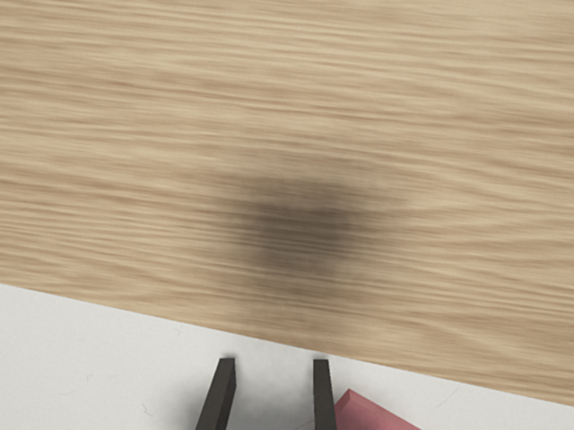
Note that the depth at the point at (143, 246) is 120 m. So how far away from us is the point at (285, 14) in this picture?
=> 97 millimetres
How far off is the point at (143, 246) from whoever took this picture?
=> I think there's been a mix-up: it looks like 119 millimetres, not 120 m.
